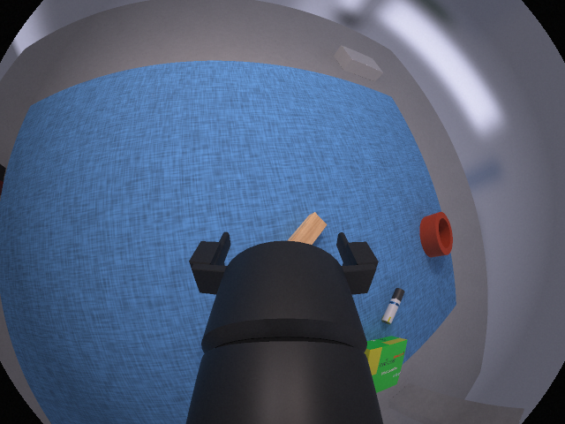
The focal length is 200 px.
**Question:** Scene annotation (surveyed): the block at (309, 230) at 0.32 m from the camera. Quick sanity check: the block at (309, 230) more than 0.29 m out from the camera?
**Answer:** yes

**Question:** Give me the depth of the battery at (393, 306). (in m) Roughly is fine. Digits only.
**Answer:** 0.35

